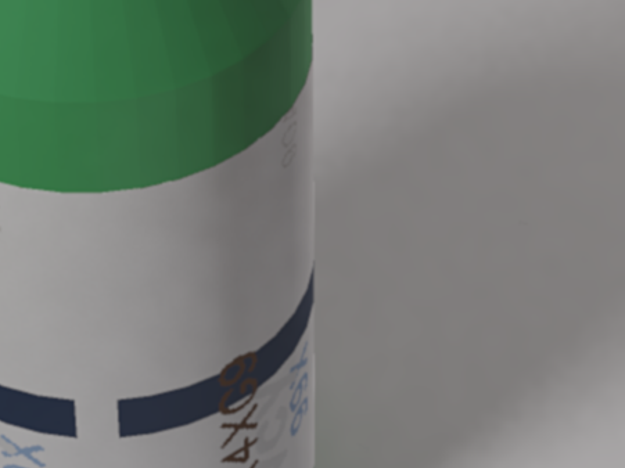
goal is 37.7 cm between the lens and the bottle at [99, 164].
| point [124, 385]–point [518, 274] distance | 13.2 cm |
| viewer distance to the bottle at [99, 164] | 51.1 cm |
